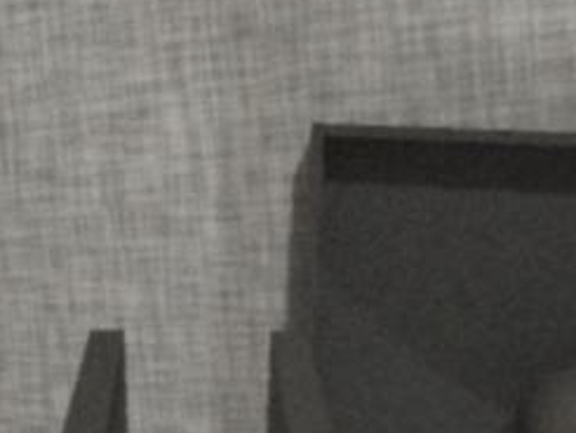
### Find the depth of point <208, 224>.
28 cm.

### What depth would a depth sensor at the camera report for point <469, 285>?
26.7 cm.

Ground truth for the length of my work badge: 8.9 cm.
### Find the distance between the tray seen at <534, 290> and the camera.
26.5 cm.

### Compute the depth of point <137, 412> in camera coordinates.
29.4 cm.

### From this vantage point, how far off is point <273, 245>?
27.8 cm.

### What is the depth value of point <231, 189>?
27.7 cm.

